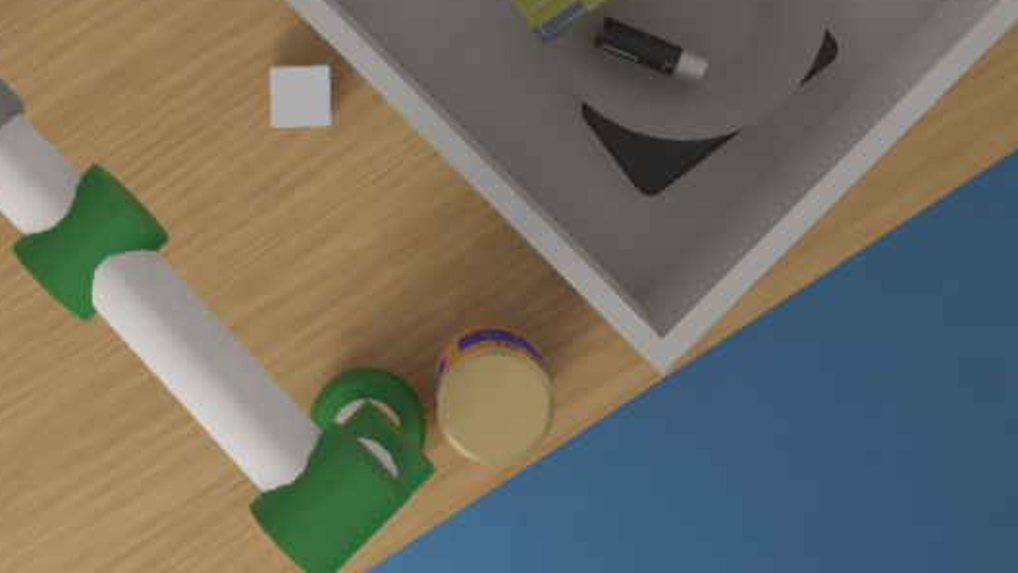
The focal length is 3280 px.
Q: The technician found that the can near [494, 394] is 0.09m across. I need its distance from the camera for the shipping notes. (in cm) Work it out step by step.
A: True size = 9.0 cm (as stated)
Edge pixels: (436, 394), (552, 394)
Apparent size = 552 - 436 = 116 px
Depth = focal length × true size / apparent size = 3280 × 9.0 / 116 = 254.5 cm
